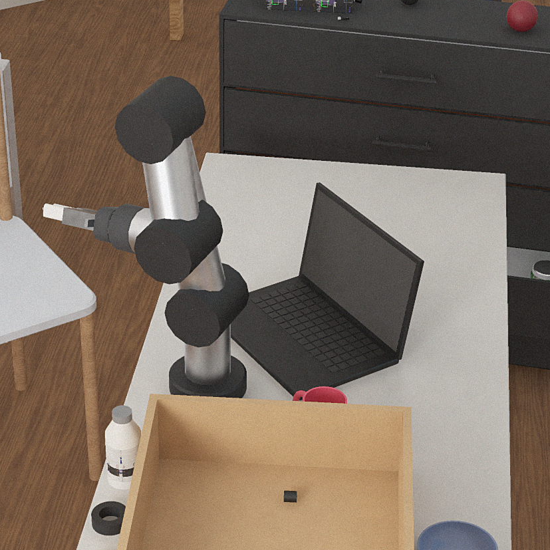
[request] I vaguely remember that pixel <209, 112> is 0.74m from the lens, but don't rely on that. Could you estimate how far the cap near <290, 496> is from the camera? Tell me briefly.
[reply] 2.34m or so.
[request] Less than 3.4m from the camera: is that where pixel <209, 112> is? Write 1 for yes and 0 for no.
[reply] 0
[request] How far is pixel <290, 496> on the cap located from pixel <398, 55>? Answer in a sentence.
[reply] The distance is about 1.33m.
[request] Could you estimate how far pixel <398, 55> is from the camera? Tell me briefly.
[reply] Somewhere near 3.37m.
